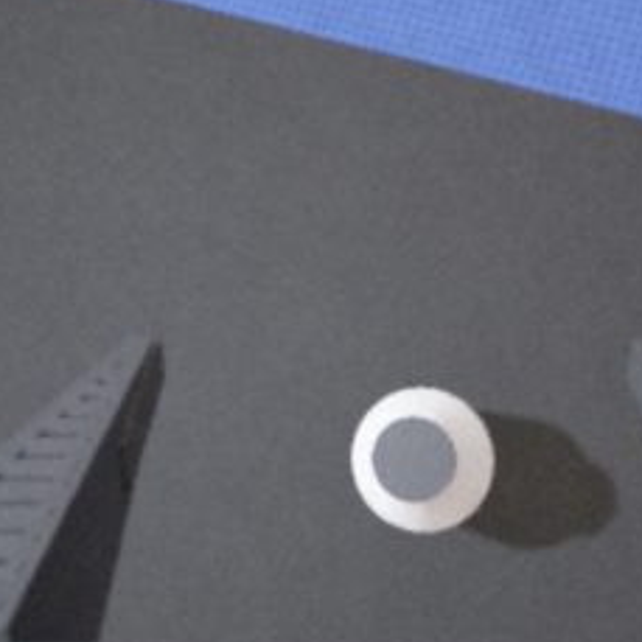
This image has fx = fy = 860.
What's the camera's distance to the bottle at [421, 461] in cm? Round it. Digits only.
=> 31
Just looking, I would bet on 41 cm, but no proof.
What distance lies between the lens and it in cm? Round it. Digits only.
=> 31
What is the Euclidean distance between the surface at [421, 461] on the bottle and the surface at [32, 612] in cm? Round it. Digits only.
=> 23
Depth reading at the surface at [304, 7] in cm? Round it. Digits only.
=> 147
